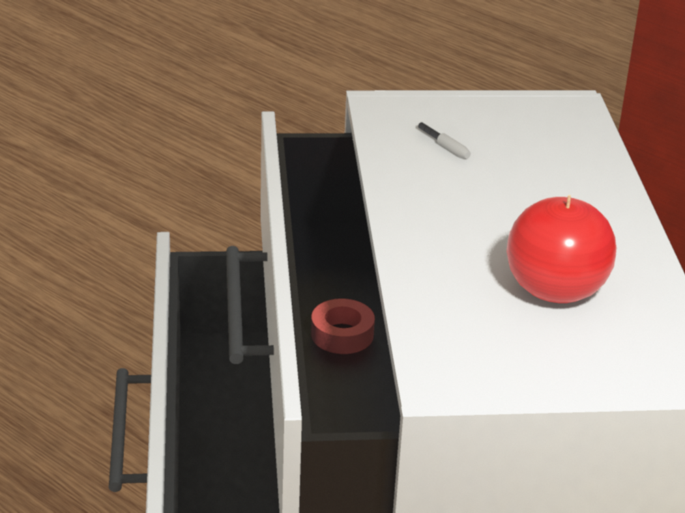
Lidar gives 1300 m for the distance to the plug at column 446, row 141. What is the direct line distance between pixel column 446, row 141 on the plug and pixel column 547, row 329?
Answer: 268 millimeters
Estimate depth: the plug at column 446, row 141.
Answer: It looks closer to 1319 millimeters, so I'd double-check that 1300 m.
